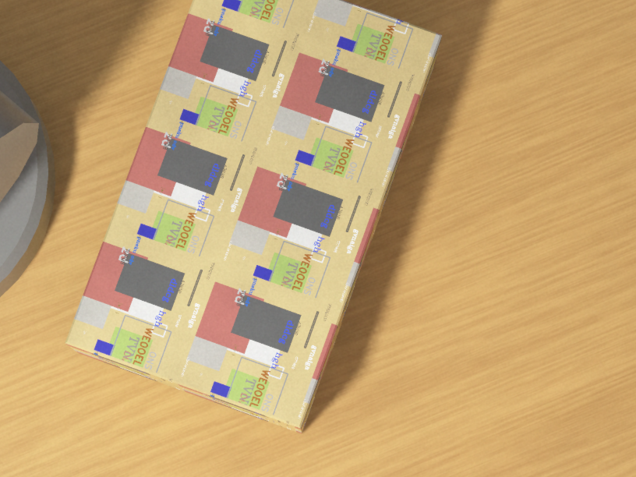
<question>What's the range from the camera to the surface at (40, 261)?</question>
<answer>Roughly 1034 mm.</answer>
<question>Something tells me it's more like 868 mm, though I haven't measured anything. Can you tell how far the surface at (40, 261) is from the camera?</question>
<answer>Roughly 1034 mm.</answer>
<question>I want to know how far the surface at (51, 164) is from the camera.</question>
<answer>Roughly 1021 mm.</answer>
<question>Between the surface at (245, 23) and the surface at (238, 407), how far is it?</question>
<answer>Roughly 158 mm.</answer>
